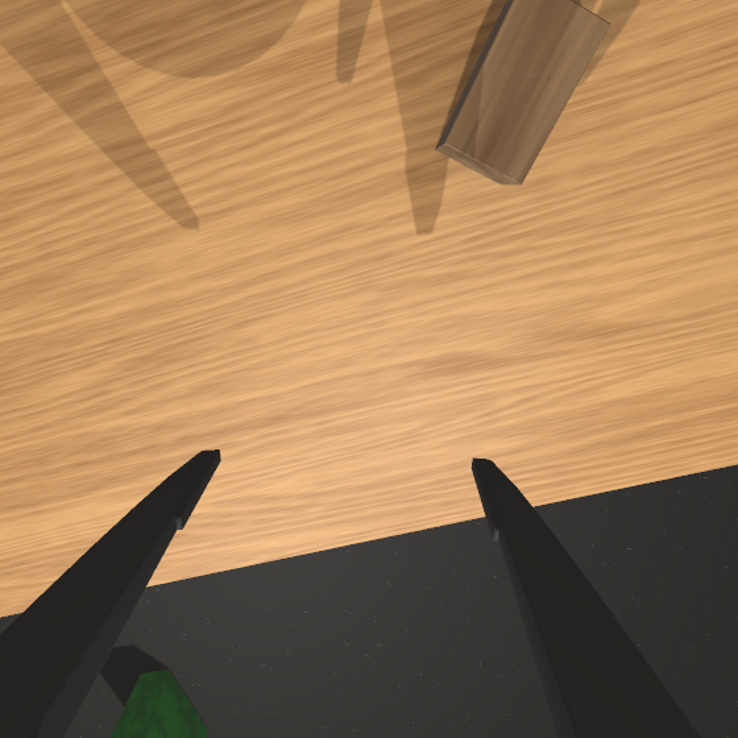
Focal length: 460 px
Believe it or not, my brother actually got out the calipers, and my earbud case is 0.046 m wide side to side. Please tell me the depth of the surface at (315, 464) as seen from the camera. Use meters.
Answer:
0.277 m.
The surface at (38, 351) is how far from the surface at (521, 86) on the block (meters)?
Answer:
0.271 m.
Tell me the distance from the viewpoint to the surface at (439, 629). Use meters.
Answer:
1.415 m.
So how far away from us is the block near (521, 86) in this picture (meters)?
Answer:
0.173 m.
